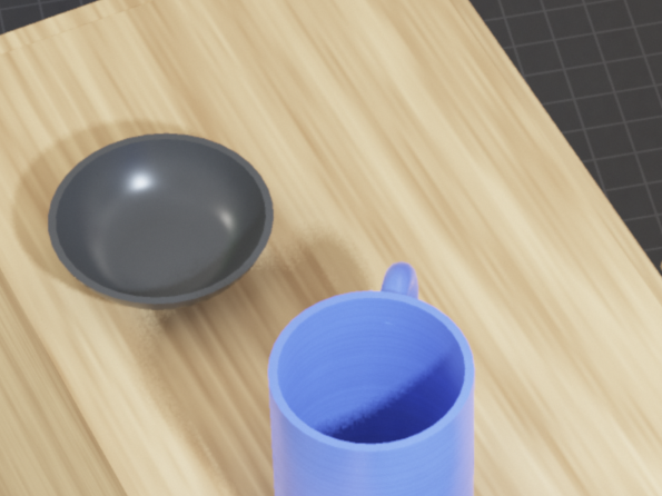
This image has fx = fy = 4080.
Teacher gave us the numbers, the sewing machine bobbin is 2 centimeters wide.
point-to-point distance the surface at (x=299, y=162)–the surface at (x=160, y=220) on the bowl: 6 centimeters.
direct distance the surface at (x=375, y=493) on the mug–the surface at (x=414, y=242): 18 centimeters.
